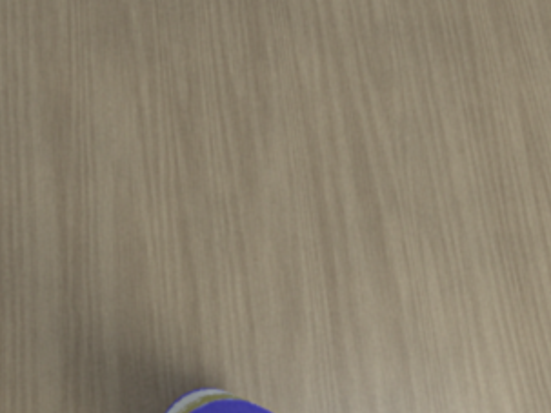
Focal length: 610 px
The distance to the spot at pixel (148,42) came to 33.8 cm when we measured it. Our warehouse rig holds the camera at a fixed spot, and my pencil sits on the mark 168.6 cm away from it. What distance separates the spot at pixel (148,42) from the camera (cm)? 33.8
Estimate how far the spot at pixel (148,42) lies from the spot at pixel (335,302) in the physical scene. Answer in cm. 17.5
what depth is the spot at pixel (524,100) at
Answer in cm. 37.8
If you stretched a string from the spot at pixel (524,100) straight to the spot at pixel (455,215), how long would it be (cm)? 8.8
